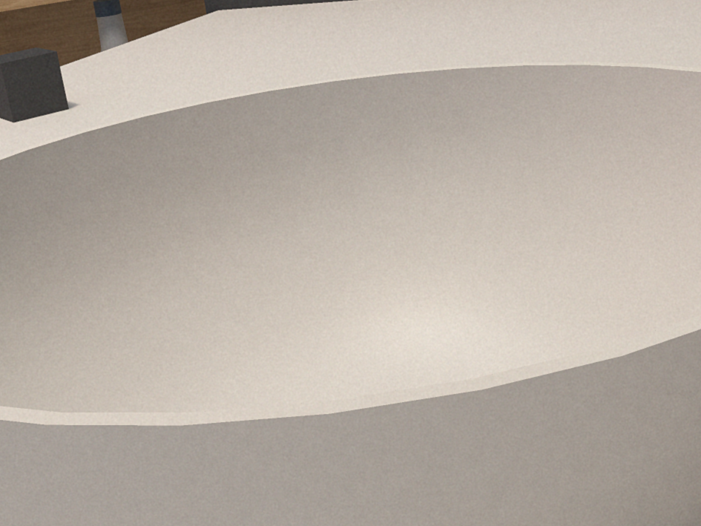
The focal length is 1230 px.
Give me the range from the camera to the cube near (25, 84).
66.4 centimeters

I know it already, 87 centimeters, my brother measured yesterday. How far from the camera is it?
87 centimeters

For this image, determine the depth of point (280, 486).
17.3 centimeters

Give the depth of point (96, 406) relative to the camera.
33.9 centimeters

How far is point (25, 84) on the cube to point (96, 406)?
57.9 centimeters

